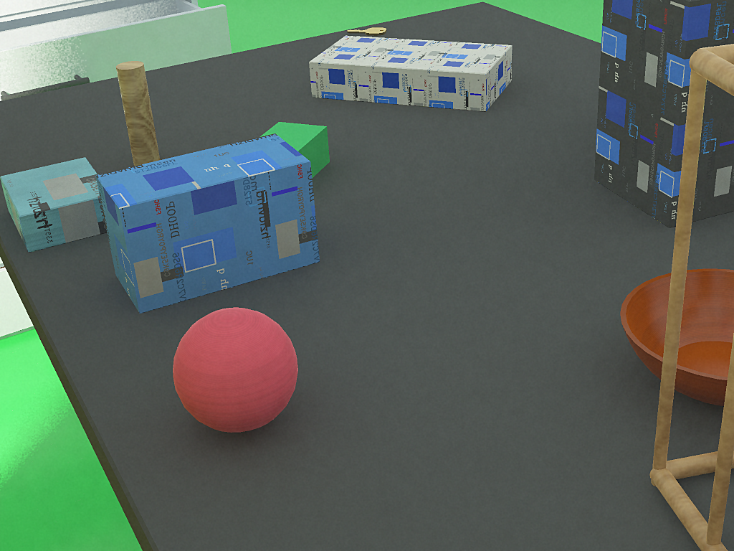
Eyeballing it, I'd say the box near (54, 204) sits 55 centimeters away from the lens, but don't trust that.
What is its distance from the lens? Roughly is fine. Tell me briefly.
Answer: 76 centimeters, roughly.
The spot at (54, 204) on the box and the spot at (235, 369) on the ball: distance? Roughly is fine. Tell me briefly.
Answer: Approximately 31 centimeters.
